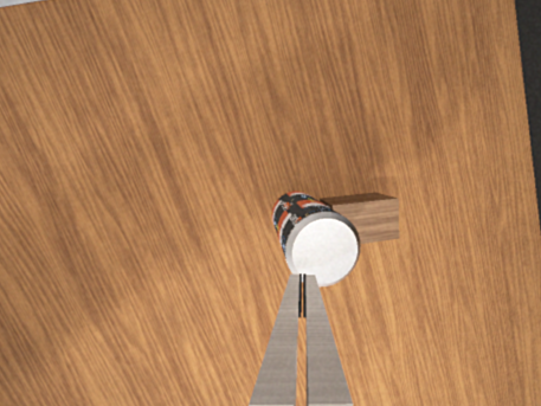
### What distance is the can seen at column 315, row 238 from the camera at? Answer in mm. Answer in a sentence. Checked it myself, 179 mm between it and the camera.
The stated value is 179 mm.

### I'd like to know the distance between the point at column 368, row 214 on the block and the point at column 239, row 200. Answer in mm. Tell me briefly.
137 mm

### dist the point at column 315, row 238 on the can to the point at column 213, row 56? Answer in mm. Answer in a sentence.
It comes to 215 mm.

